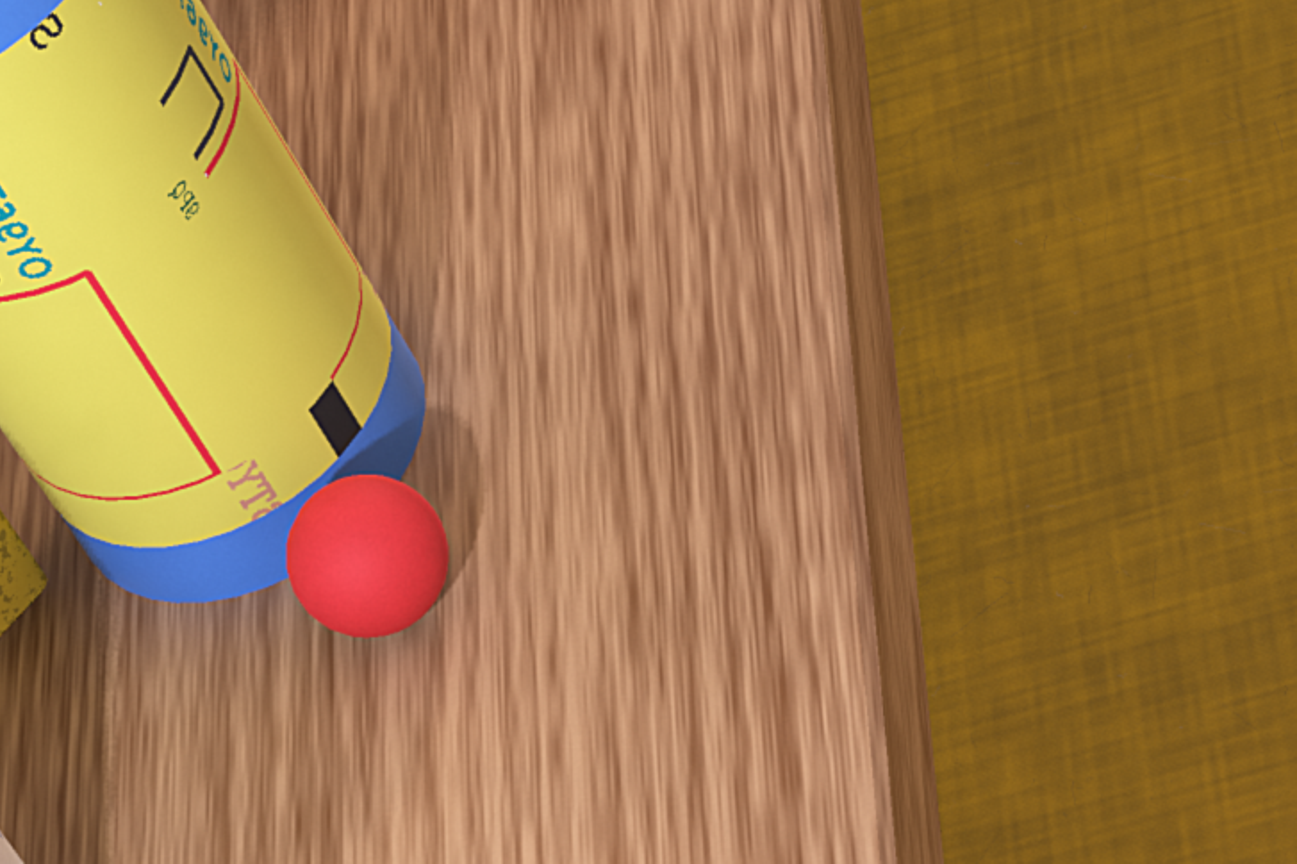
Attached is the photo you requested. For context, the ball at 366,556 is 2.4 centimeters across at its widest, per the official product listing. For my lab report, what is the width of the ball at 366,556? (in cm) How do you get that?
True size = 2.4 cm, as given
Answer: 2.4 cm
